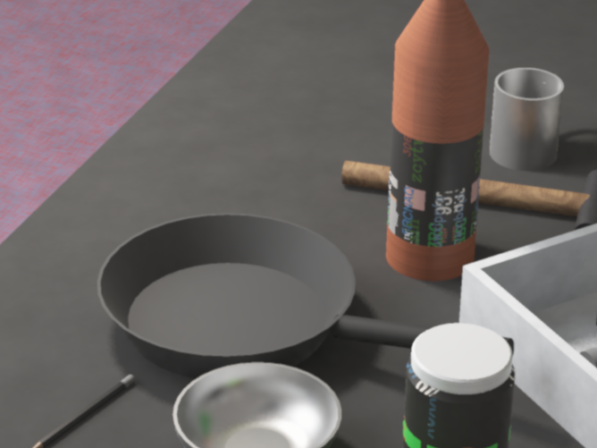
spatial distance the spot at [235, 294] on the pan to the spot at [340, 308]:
0.12 m.
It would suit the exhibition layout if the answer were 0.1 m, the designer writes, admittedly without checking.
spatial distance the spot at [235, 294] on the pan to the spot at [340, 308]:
0.12 m.
